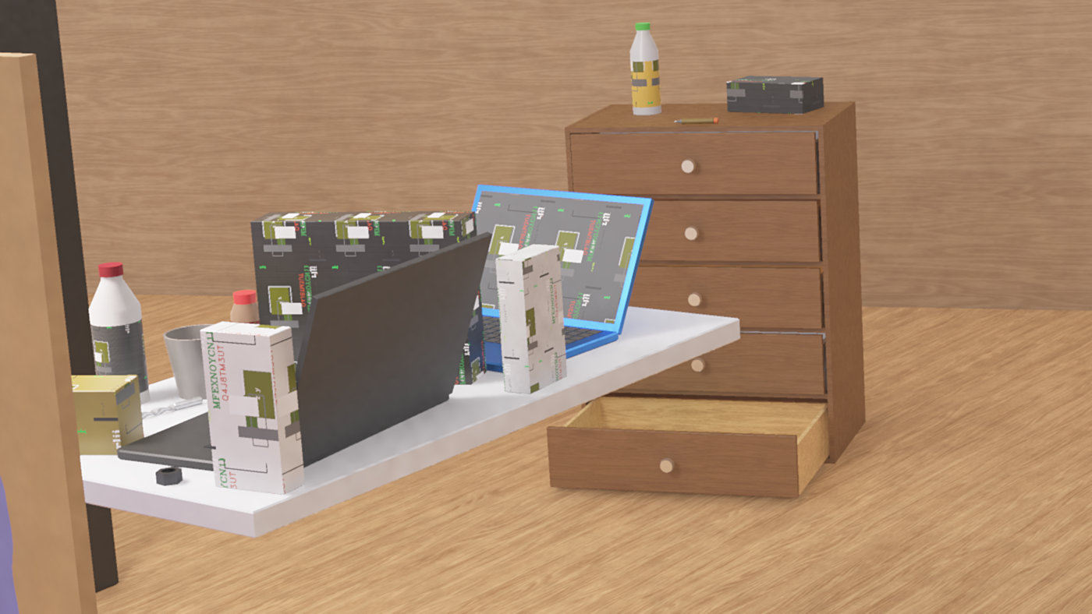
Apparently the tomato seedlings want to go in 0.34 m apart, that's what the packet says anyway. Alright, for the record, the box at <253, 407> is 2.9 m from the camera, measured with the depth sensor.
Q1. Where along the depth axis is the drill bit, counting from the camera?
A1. 3.33 m

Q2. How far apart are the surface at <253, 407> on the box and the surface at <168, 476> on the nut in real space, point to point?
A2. 0.17 m

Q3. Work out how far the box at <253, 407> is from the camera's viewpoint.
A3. 2.9 m

